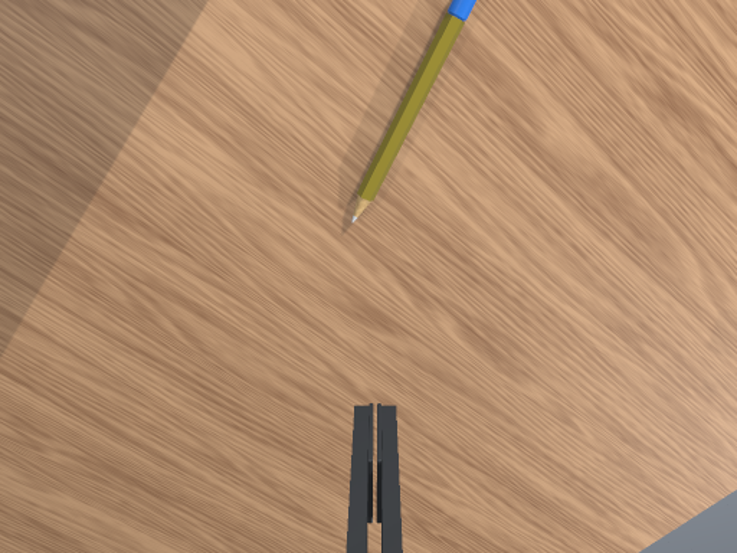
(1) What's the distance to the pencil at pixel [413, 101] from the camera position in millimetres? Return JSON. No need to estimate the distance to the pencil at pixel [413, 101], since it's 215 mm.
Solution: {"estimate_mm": 215}
